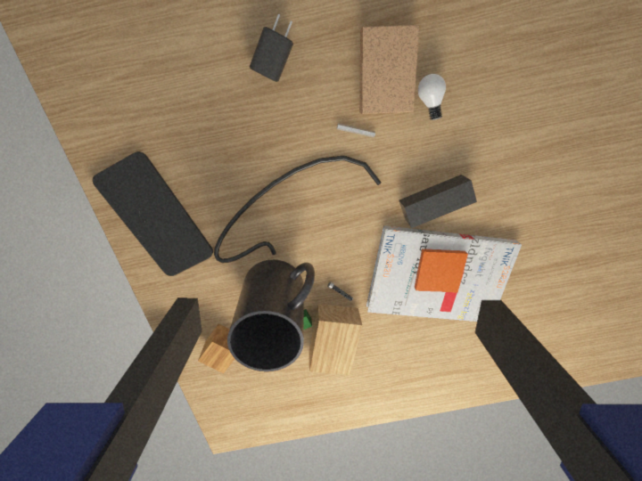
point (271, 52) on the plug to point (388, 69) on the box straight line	11.6 cm
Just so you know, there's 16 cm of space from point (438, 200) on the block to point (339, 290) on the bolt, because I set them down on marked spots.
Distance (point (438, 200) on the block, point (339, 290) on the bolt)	16 cm
